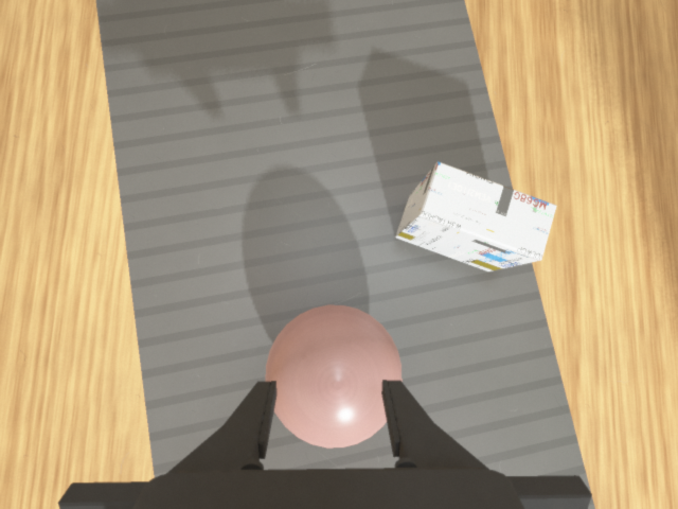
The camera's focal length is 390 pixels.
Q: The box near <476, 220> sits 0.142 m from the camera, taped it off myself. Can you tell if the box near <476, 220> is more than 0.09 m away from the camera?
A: Yep.
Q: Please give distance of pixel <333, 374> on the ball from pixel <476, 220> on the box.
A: 0.075 m.
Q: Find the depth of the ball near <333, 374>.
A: 0.125 m.
